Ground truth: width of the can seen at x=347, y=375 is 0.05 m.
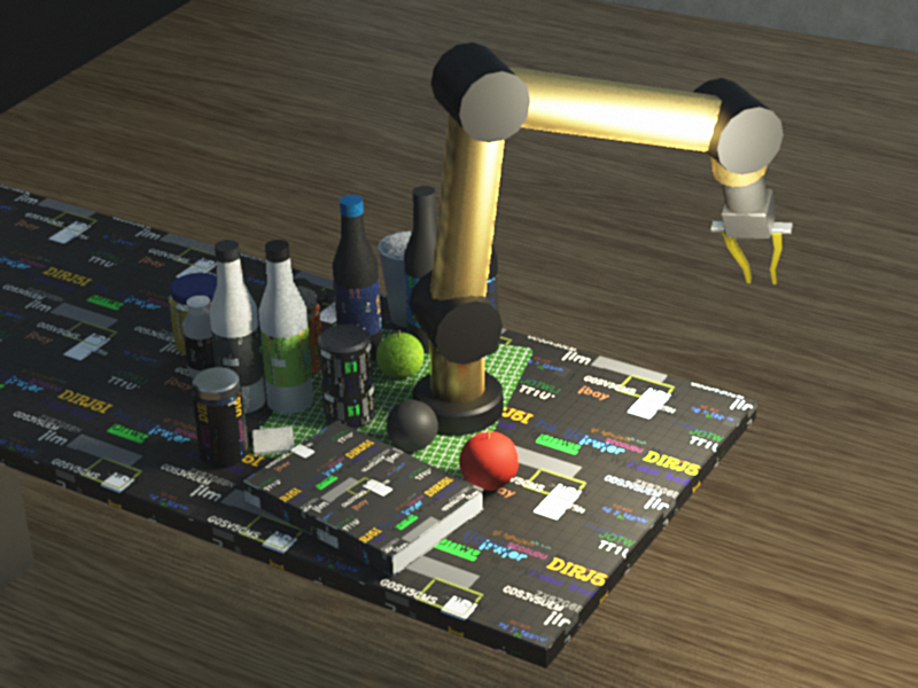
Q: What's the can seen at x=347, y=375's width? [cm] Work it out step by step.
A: Physical size ~ 5.0 cm (given)
Answer: 5.0 cm
